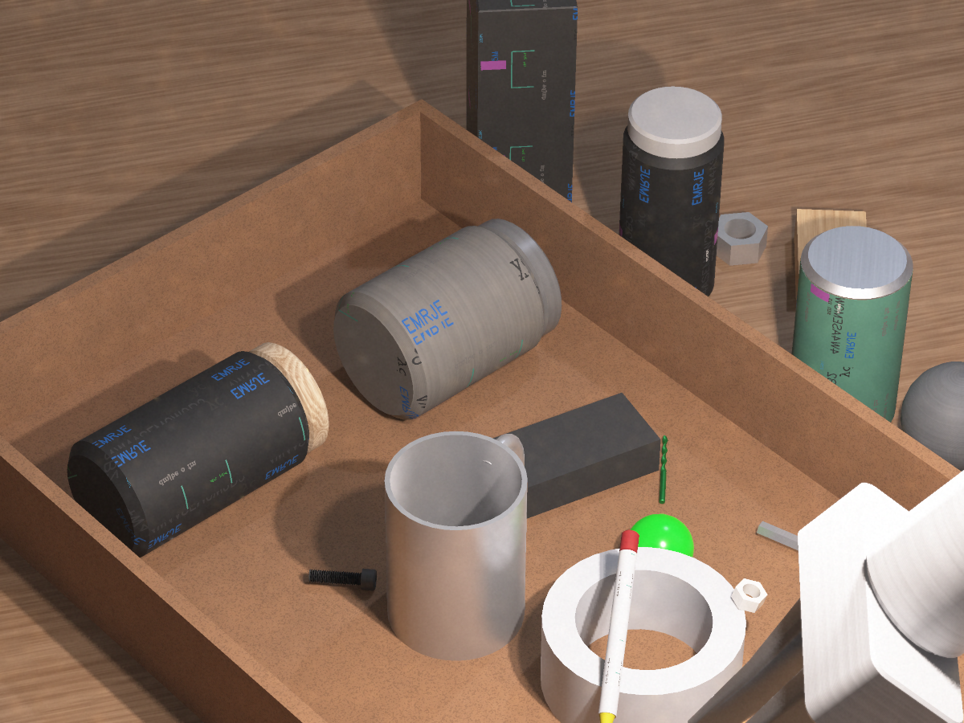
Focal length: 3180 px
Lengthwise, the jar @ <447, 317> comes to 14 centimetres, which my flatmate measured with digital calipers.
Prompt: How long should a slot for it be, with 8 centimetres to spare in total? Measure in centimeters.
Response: 22 centimetres

